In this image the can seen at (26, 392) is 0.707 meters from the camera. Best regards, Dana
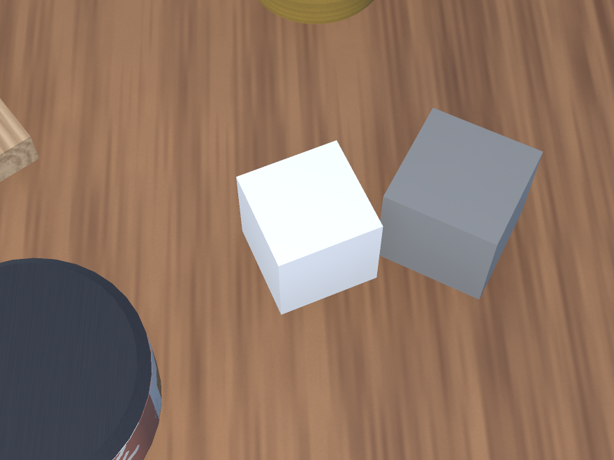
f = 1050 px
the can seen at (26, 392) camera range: 0.707 meters
